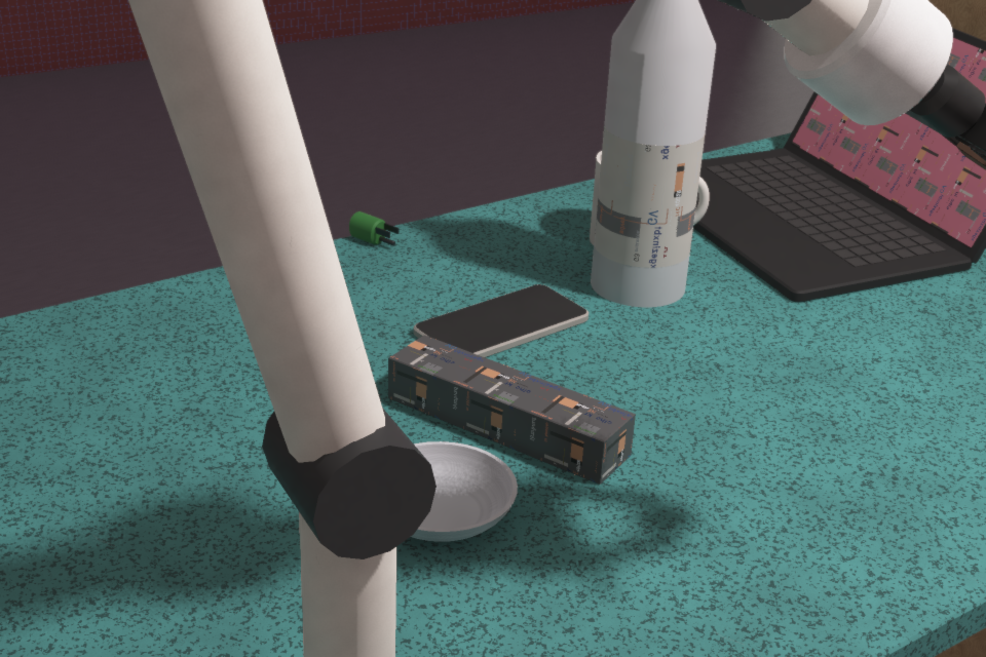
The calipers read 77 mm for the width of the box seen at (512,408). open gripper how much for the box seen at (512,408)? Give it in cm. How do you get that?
Actual span = 7.7 cm, as given
Answer: 7.7 cm
